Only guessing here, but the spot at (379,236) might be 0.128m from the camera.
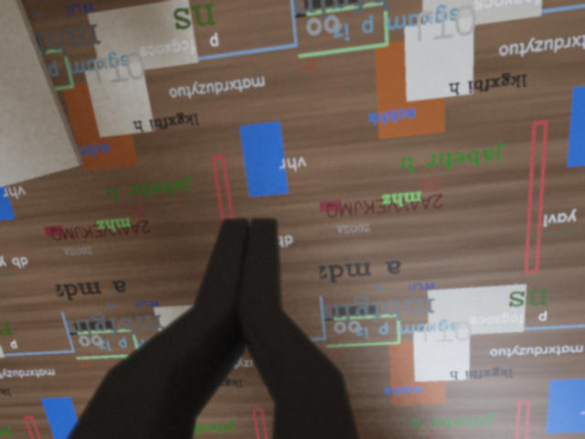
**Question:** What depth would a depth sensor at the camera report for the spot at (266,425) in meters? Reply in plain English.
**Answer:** Roughly 0.225m.

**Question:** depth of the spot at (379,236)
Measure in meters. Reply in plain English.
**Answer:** Close to 0.188m.

